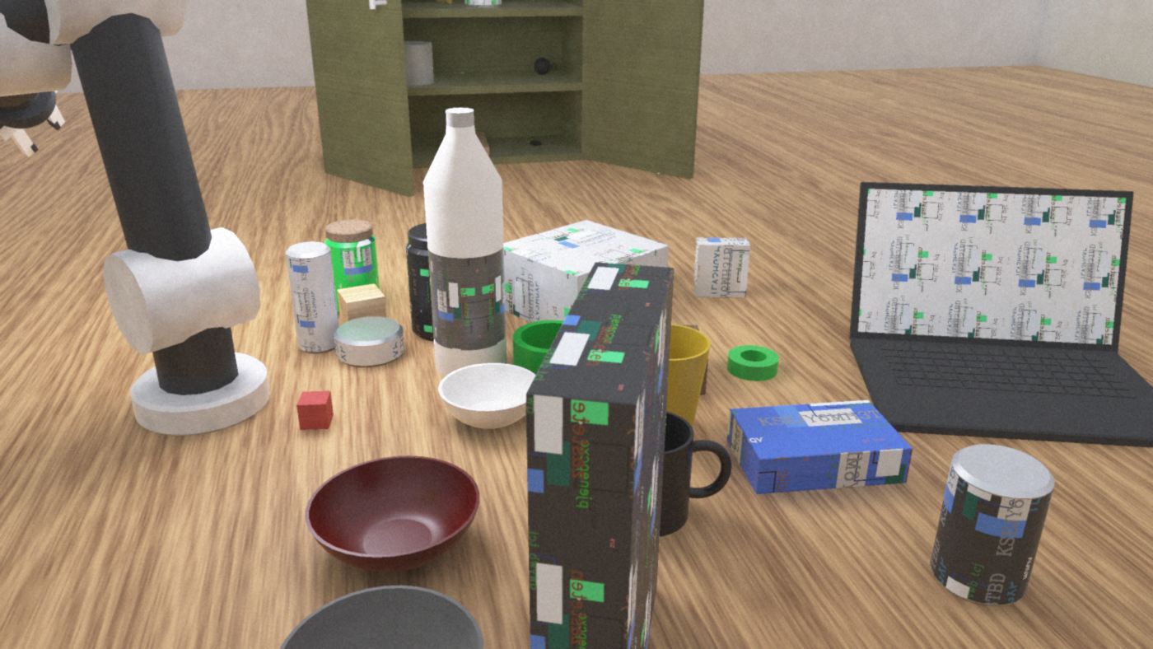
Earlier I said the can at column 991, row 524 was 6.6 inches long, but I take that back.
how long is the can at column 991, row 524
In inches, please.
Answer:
4.9 inches.
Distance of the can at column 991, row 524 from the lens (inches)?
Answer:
26.5 inches.
